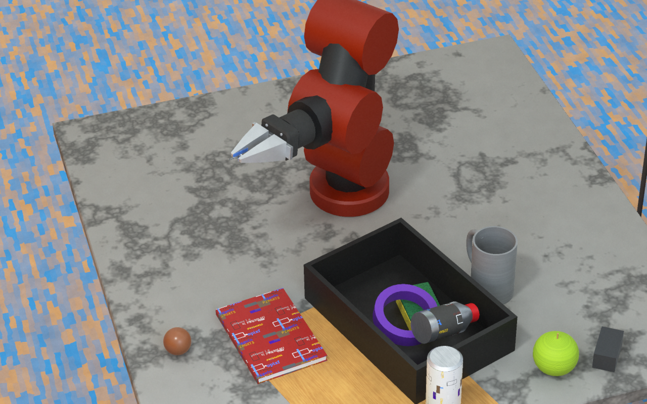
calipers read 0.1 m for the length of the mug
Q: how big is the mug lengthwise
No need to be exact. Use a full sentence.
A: The span of the mug along its longest direction is 0.1 m.
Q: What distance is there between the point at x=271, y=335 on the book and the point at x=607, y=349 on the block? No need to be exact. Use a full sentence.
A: Going straight from the point at x=271, y=335 on the book to the point at x=607, y=349 on the block covers 0.5 m.
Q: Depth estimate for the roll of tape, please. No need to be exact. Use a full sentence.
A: The camera is separated from the roll of tape by 2.5 m.
